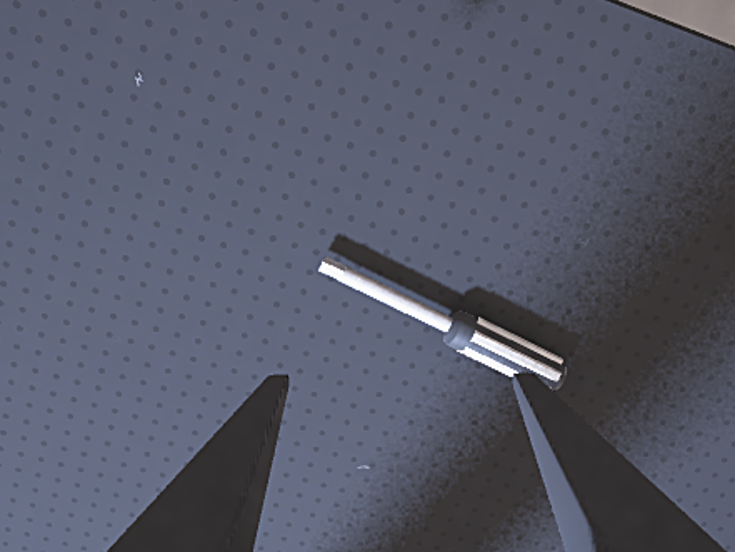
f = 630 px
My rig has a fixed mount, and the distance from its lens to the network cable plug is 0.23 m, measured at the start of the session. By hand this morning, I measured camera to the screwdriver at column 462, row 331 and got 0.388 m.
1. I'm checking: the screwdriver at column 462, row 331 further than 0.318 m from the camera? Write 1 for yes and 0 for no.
1
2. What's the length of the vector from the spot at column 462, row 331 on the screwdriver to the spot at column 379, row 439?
Approx. 0.111 m
